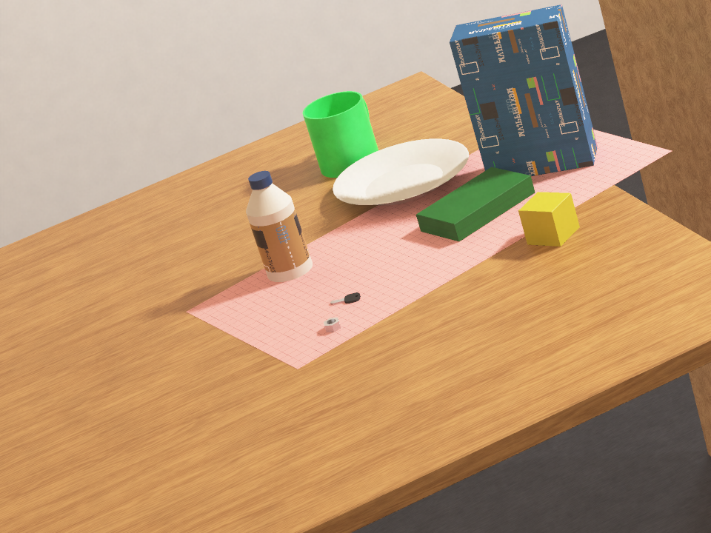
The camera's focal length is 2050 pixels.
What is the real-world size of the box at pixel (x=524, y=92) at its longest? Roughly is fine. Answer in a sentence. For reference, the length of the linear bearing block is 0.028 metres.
I make the box at pixel (x=524, y=92) about 0.2 metres.

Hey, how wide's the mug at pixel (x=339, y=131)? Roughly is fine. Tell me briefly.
Probably around 0.1 metres.

